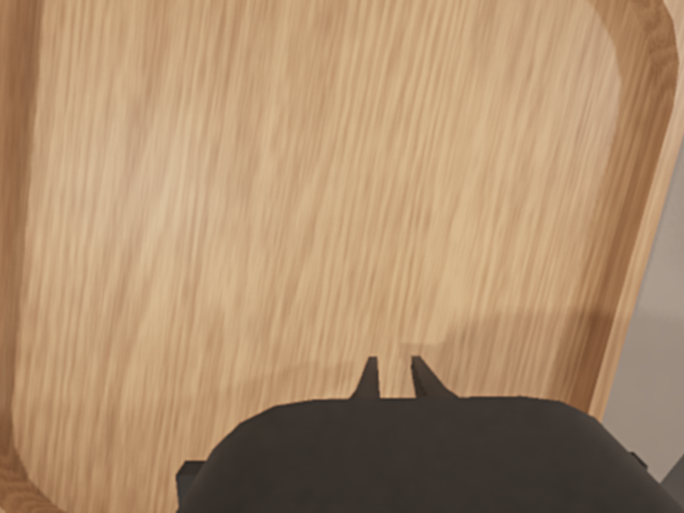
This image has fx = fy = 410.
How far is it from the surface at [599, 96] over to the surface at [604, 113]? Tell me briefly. About 0.008 meters.
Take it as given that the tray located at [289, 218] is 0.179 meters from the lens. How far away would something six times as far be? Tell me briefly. Going by the figure you gave, it's 1.074 meters.
